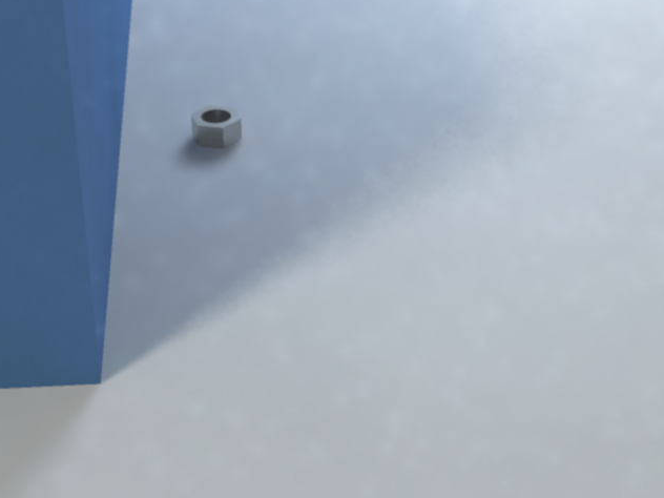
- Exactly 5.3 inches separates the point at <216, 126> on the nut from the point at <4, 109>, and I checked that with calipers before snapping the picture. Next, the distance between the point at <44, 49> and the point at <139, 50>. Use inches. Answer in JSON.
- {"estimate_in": 7.8}
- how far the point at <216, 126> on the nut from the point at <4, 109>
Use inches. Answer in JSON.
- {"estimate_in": 5.3}
